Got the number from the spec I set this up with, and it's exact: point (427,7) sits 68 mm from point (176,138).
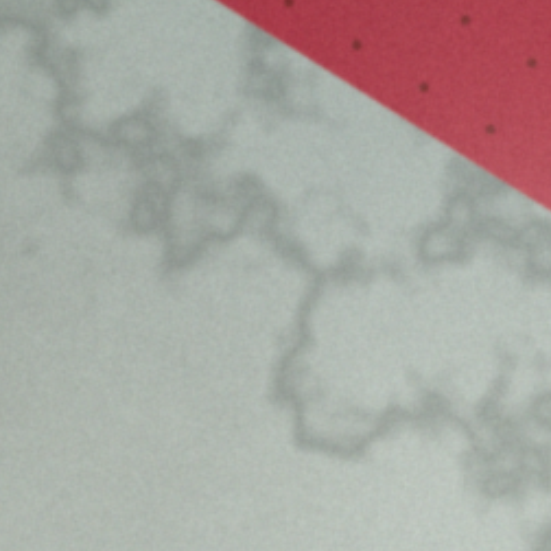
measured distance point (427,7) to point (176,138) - 68 mm
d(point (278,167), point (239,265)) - 25 mm
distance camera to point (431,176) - 195 mm
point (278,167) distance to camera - 196 mm
